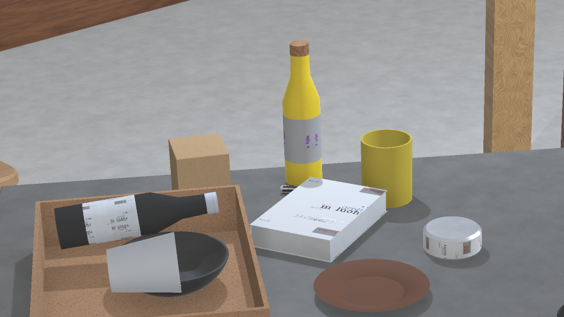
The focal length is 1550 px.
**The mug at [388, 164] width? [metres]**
0.08 m.

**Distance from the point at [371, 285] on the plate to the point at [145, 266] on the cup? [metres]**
0.33 m.

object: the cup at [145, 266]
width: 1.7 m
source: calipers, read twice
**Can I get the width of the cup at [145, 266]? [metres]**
That 1.7 m doesn't fit this picture. I'd estimate 0.09 m.

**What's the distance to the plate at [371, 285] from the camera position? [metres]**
2.16 m.

